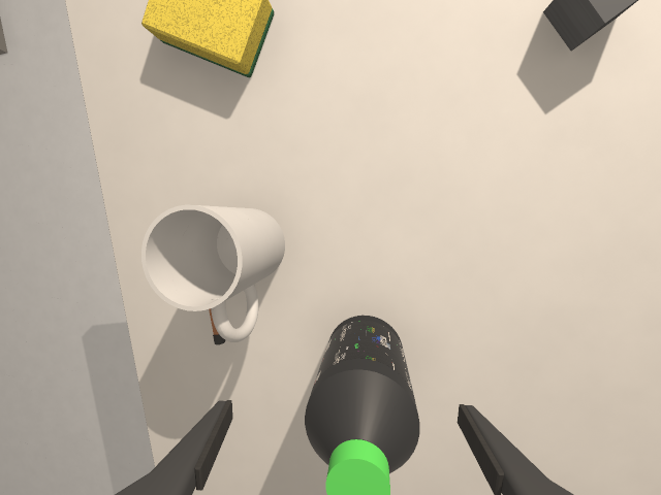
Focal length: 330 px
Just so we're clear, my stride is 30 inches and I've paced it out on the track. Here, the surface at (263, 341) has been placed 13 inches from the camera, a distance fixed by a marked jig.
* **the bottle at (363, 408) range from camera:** 7 inches.
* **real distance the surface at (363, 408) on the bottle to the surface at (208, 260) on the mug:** 8 inches.
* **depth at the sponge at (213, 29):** 11 inches.
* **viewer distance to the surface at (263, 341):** 13 inches.
